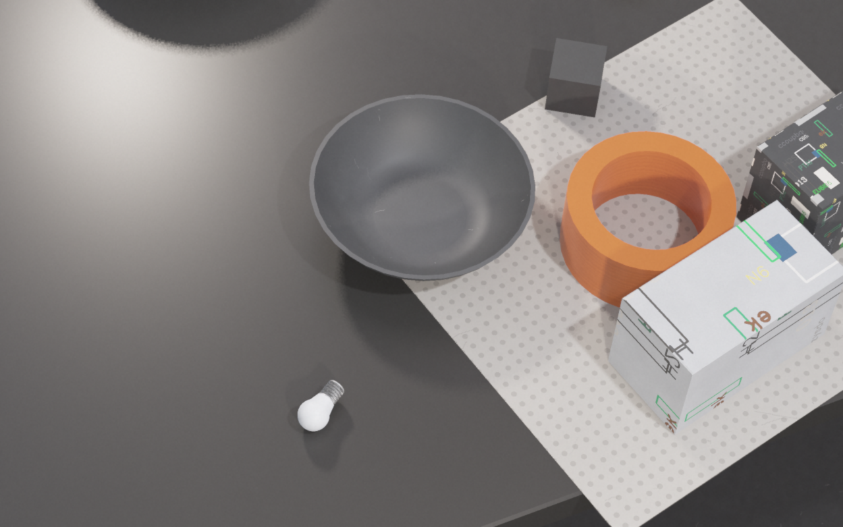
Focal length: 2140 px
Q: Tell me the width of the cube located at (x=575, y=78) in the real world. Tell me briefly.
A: 0.03 metres
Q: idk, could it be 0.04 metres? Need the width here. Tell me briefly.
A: About 0.03 metres across.
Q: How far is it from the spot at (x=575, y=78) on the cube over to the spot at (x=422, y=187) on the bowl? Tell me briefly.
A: About 0.13 metres apart.
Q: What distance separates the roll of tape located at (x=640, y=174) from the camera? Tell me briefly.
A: Close to 1.39 metres.
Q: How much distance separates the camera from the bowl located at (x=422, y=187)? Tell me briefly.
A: 1.4 metres.
